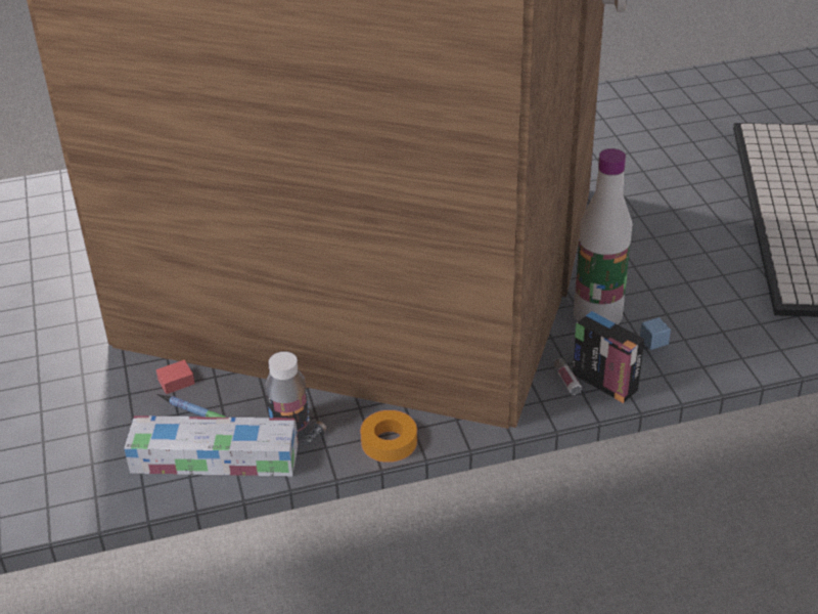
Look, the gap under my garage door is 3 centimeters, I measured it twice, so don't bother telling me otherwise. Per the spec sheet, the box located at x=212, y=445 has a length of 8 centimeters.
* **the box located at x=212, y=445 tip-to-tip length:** 8 centimeters
